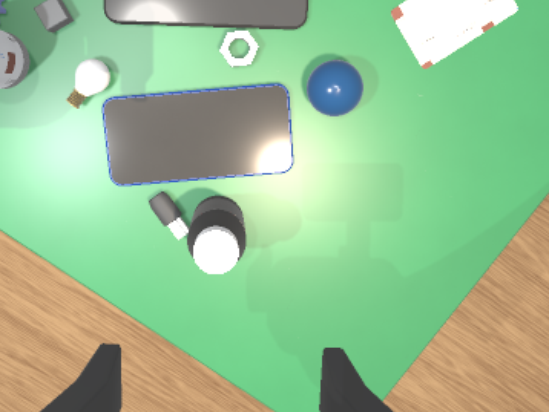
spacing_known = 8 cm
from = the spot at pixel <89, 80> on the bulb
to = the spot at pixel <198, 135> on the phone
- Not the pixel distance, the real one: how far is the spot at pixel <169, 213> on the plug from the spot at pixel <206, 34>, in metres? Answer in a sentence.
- It comes to 0.124 meters.
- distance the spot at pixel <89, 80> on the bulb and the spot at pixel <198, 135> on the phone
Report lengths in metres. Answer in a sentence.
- I get 0.08 meters.
